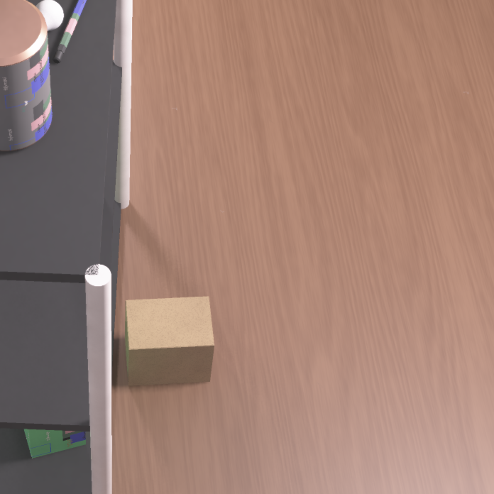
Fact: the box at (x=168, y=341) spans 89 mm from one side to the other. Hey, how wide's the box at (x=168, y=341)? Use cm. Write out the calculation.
True span ~ 8.9 cm (given)
Answer: 8.9 cm
